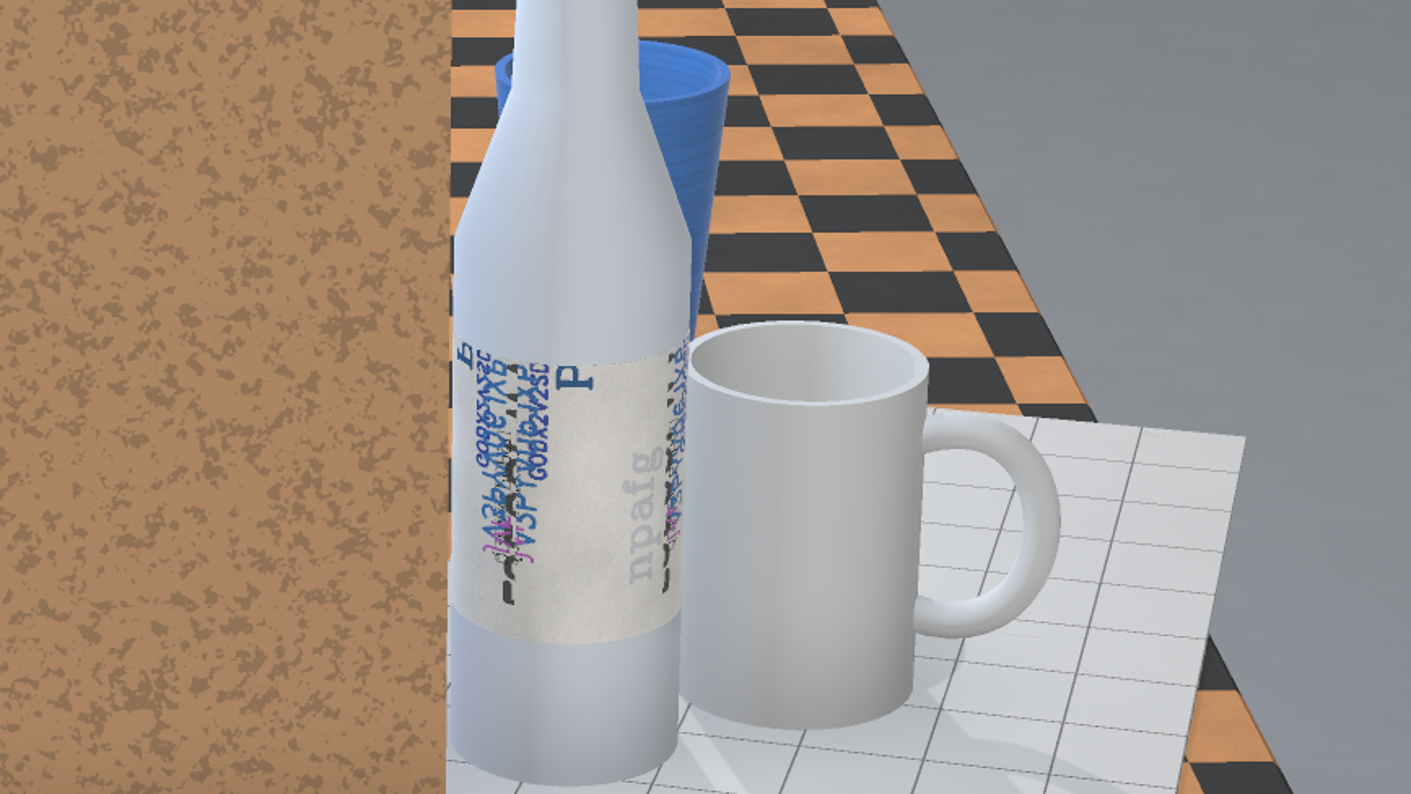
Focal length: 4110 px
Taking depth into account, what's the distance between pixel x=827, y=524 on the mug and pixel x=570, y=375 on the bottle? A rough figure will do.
4 inches
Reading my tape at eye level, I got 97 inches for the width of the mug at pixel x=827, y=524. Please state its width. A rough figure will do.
About 4 inches, going by the photo. Is 97 inches a typo?
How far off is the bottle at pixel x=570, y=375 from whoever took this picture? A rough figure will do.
40 inches
